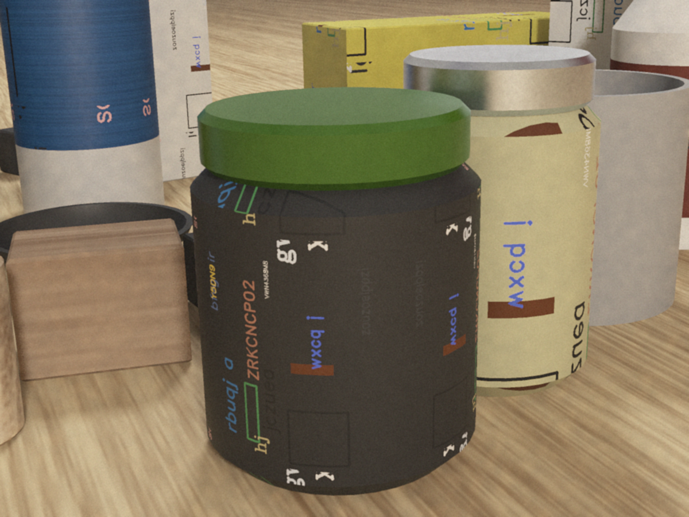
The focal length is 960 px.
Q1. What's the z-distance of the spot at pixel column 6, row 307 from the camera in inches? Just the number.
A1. 10.6

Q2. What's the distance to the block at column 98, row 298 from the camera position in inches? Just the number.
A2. 12.2

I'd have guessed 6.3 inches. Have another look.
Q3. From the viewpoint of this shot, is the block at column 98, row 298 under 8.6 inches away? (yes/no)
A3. no

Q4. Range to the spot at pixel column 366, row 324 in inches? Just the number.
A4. 8.8

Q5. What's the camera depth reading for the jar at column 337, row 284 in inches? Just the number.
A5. 8.7

